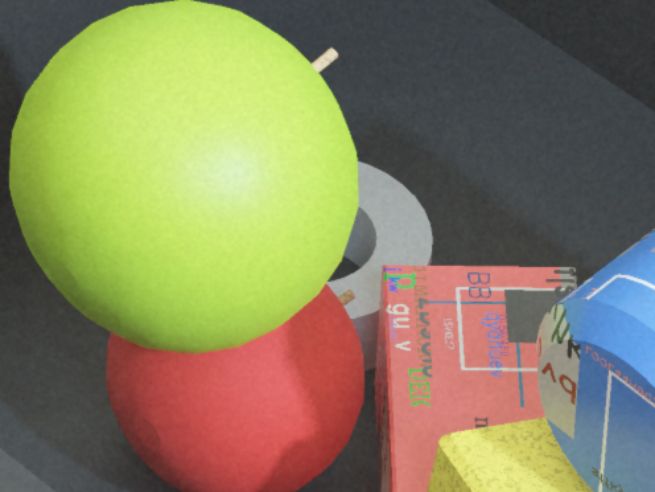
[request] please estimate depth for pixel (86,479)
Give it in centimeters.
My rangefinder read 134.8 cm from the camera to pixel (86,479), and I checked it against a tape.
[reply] 134.8 cm
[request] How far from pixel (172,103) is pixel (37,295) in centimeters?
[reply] 20.1 cm
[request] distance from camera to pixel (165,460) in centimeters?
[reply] 131.1 cm
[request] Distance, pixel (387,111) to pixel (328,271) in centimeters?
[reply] 22.7 cm
